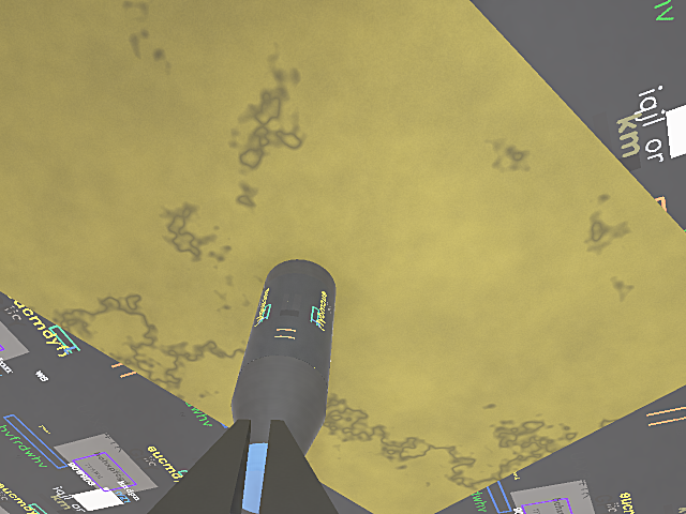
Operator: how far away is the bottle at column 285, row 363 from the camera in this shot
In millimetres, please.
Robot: 244 mm
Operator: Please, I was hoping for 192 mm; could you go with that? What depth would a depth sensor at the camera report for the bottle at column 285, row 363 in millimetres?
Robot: 244 mm
